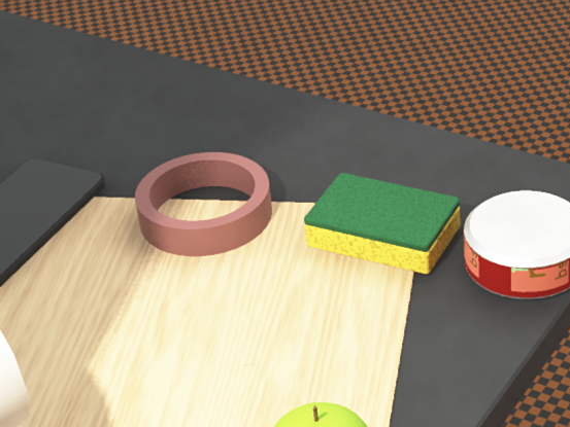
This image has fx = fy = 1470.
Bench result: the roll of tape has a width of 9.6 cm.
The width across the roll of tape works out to 9.6 cm.
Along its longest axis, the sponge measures 10.2 cm.
